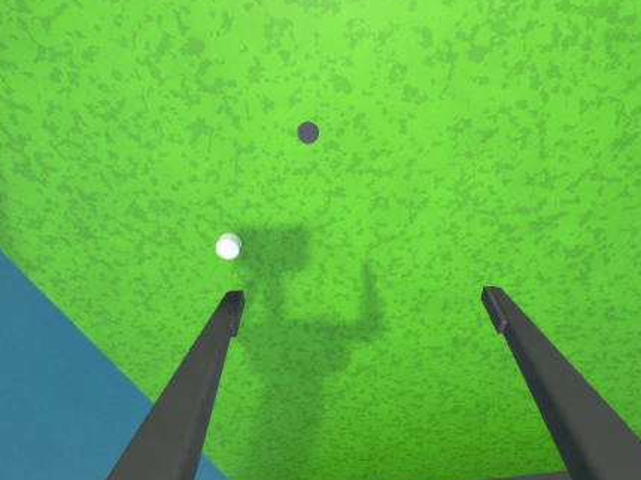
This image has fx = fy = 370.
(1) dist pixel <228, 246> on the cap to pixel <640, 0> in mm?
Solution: approximately 469mm
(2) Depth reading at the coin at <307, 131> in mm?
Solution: approximately 381mm
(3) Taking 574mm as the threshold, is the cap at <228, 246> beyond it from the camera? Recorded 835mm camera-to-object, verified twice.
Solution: yes
